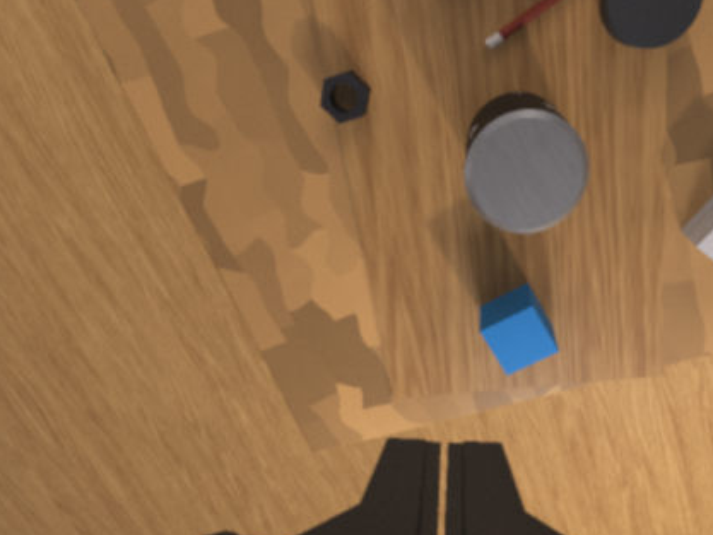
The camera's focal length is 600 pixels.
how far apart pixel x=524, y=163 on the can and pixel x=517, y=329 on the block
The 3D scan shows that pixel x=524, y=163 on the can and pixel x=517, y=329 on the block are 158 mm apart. 158 mm
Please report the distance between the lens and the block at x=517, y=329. 462 mm
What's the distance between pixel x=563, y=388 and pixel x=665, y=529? 1110 mm
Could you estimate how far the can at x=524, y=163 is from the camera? 353 mm
